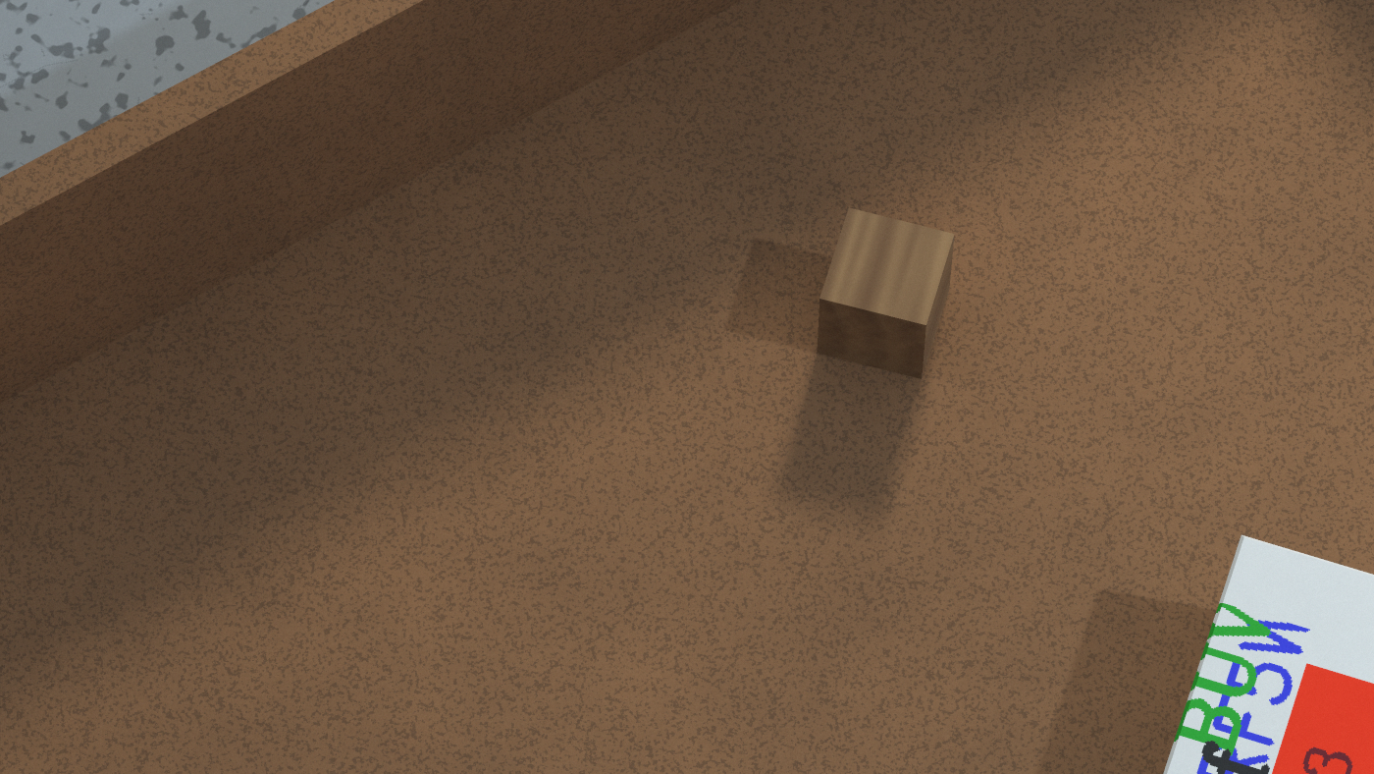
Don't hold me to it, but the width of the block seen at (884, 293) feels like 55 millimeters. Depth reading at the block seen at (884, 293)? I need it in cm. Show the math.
Actual size ≈ 2.8 cm
Opposite edges: (826, 278), (943, 308)
Size in the image = √((943 − 826)² + (308 − 278)²) = 121 px
Focal length ≈ 5160 px
Distance = focal length × actual size / size in the image = 5160 × 2.8 / 121 = 119.4 cm
